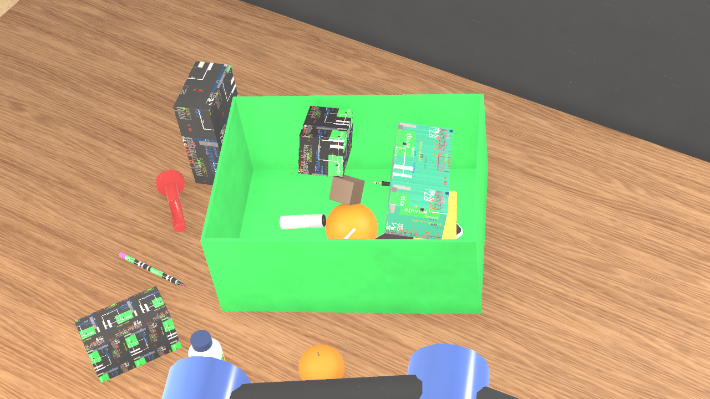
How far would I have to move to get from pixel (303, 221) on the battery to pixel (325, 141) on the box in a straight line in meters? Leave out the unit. 0.13
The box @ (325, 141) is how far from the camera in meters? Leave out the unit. 2.05
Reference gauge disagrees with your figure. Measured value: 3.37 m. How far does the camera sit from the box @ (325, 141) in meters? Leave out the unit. 3.37
